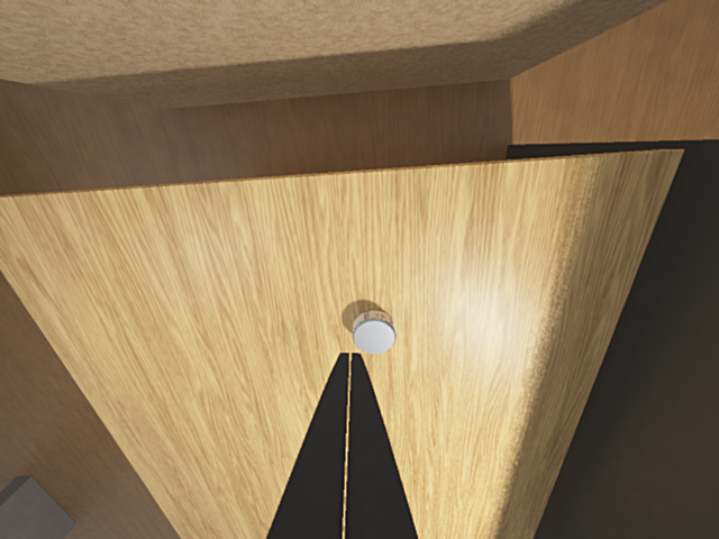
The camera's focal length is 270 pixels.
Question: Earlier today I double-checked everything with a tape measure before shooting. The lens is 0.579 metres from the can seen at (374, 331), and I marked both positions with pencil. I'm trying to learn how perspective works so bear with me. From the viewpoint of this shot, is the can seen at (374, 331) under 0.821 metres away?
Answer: yes

